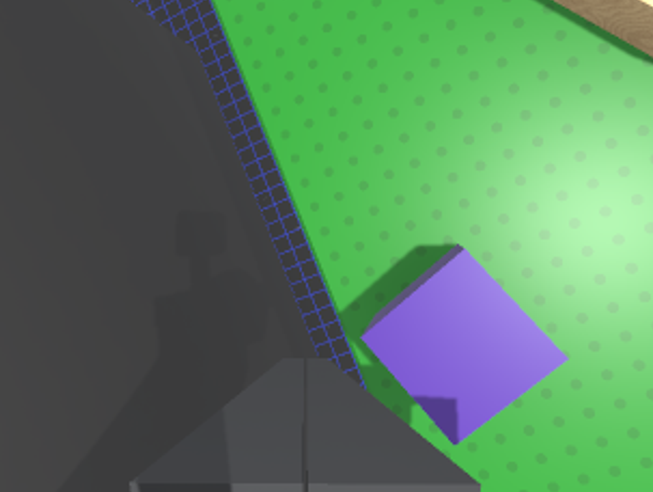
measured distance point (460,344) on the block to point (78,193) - 0.506 meters.
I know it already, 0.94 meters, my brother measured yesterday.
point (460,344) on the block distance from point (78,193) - 0.94 meters.
